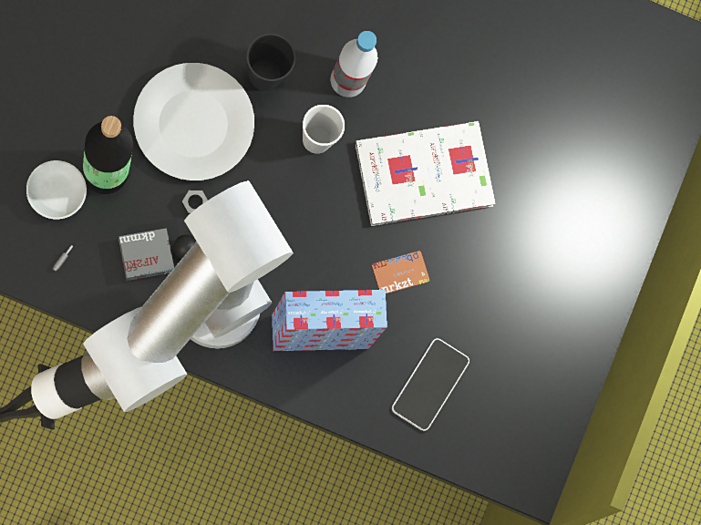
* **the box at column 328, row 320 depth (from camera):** 3.65 m
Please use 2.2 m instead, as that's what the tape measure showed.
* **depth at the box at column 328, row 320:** 2.2 m
